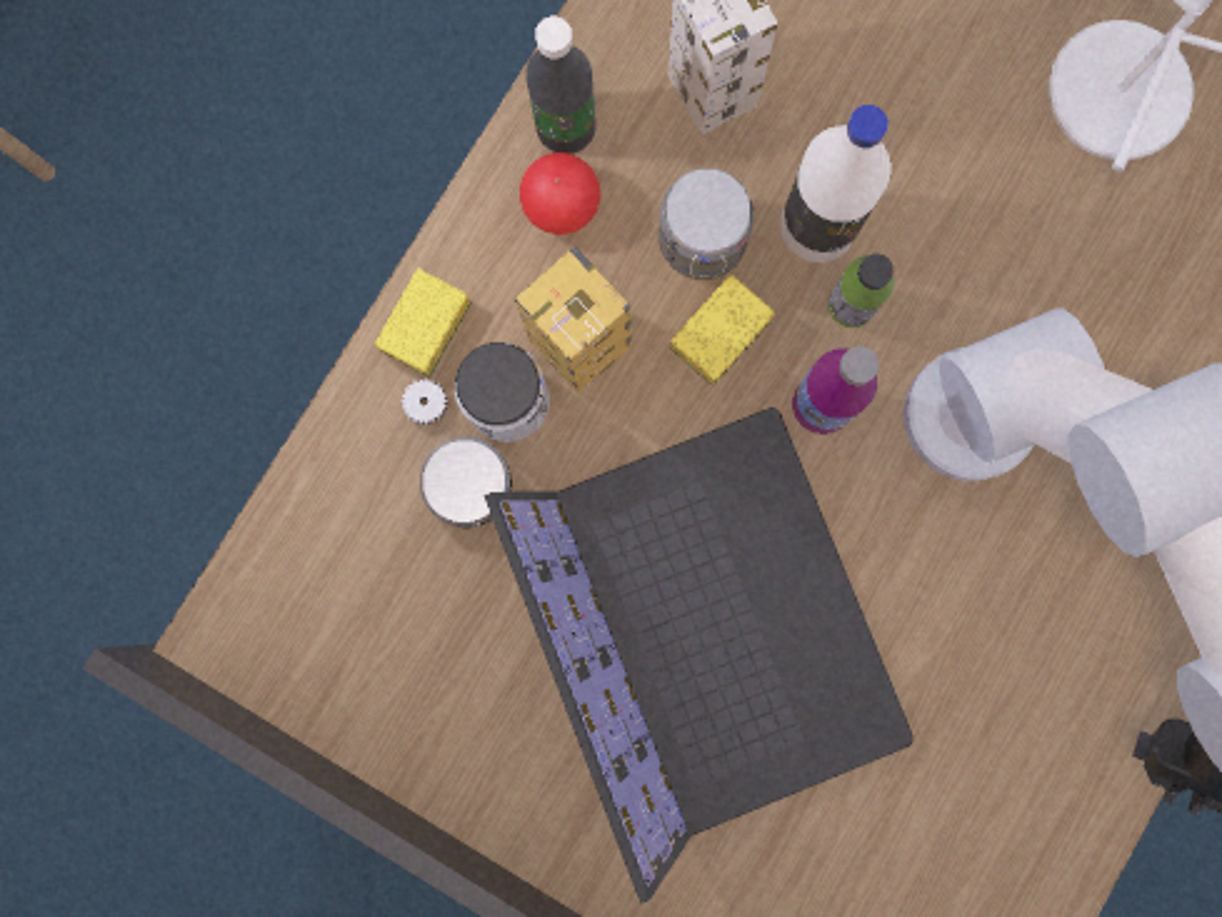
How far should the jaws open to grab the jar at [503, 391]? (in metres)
0.09

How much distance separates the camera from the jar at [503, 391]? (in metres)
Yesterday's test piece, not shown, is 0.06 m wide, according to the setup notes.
1.28

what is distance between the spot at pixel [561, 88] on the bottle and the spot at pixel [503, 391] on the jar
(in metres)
0.27

